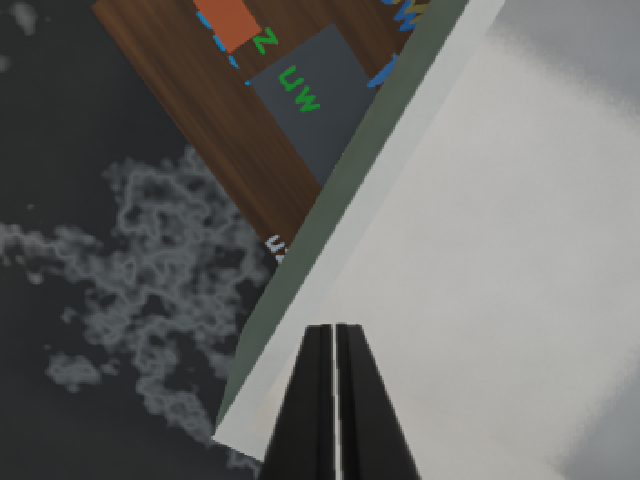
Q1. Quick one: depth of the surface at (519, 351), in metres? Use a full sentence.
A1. Along the camera's viewing axis, the surface at (519, 351) is 0.196 metres out.

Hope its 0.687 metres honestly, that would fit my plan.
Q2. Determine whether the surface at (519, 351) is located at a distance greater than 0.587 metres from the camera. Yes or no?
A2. No.

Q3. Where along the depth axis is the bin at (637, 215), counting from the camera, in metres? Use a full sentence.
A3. Measured from the camera, the bin at (637, 215) is 0.176 metres away.

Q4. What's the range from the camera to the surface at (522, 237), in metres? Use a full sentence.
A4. The surface at (522, 237) is at a depth of 0.179 metres.

